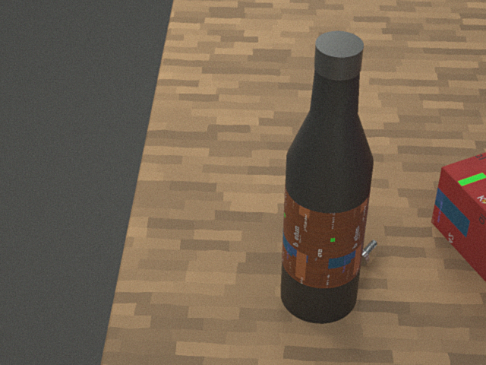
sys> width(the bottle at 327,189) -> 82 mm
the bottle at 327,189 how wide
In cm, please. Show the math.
Actual size ≈ 8.2 cm (as stated)
No estimate is needed, so the answer is 8.2 cm.
